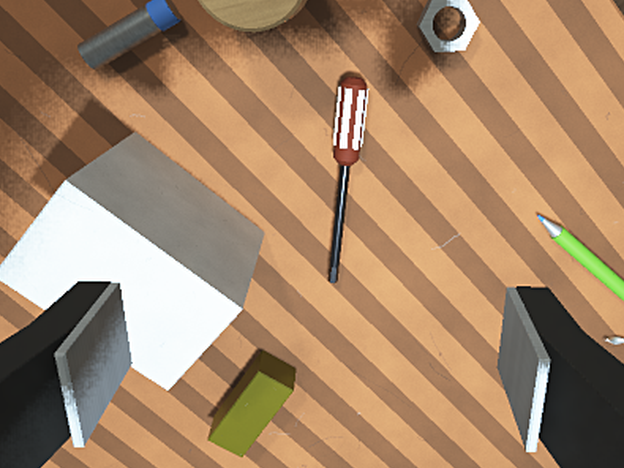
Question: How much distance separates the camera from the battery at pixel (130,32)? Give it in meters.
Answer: 0.306 m.

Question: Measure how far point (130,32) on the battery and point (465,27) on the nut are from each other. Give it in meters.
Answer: 0.162 m.

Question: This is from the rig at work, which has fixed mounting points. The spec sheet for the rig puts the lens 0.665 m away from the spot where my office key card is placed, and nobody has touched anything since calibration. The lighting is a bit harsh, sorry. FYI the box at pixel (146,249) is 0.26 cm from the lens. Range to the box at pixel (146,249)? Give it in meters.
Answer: Roughly 0.26 m. The 0.26 cm figure must have the wrong number or unit.

